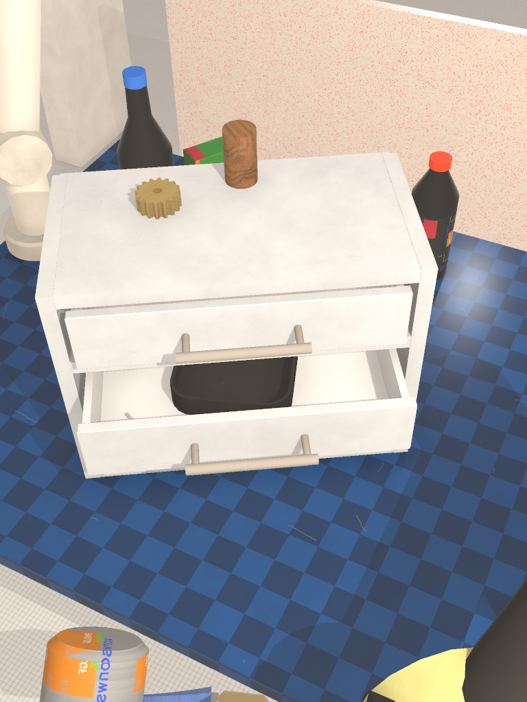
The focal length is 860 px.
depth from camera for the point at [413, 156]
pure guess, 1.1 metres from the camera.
roughly 1.536 metres

